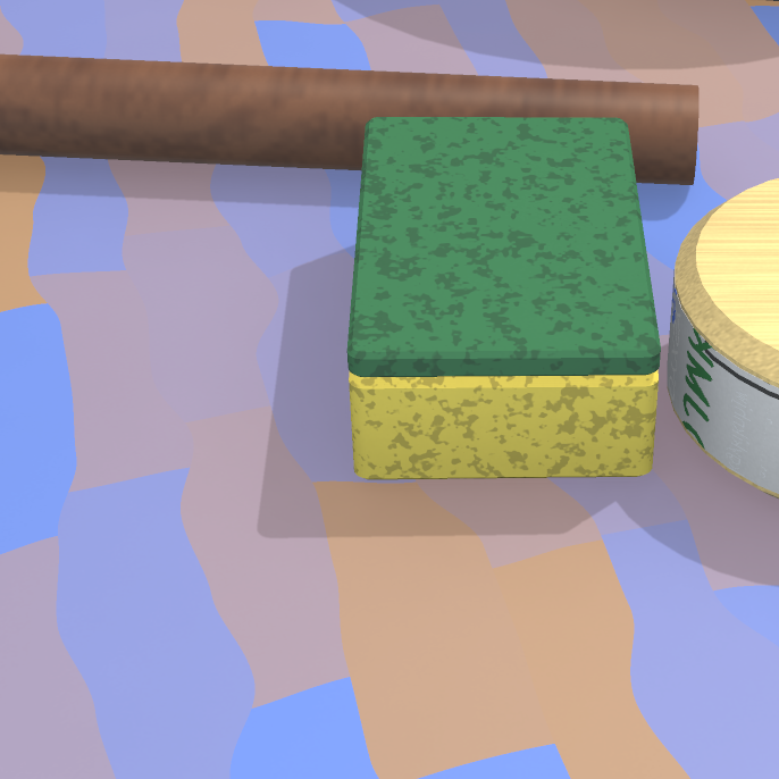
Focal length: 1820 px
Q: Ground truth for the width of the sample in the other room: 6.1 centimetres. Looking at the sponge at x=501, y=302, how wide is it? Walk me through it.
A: Depth ≈ 35.9 cm
Edge pixels: (351, 298), (653, 298)
Apparent size = 653 - 351 = 302 px
Physical size = depth × apparent size / focal length = 35.9 × 302 / 1820 = 6.0 cm
